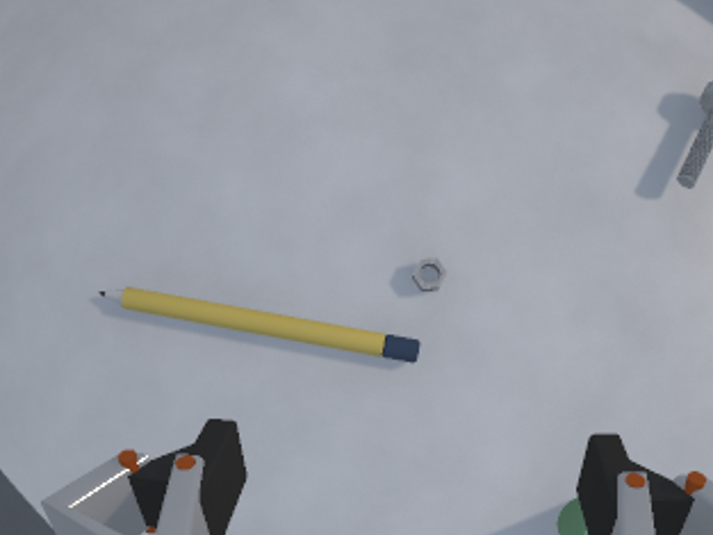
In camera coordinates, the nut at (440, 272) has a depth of 23.5cm.
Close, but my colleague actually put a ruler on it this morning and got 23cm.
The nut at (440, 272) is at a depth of 23cm.
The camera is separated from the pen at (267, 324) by 22.6cm.
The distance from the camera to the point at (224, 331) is 23.6cm.
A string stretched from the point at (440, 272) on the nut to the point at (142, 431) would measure 14.7cm.
